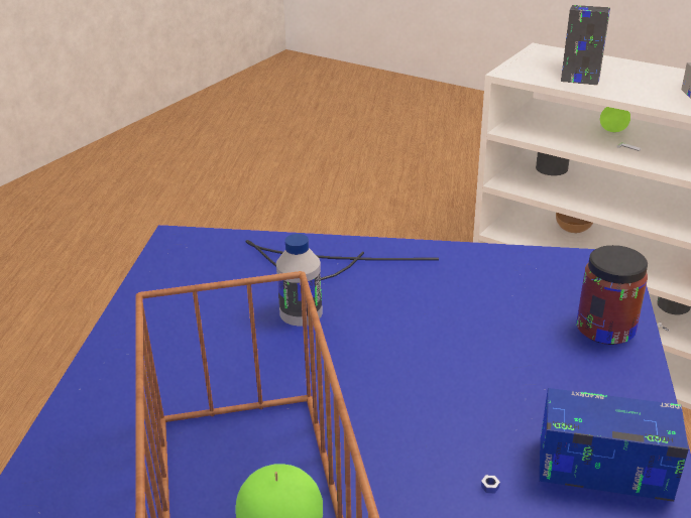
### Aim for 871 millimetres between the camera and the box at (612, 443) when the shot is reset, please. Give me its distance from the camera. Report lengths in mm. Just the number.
837

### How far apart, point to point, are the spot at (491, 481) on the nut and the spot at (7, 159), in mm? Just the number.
3120

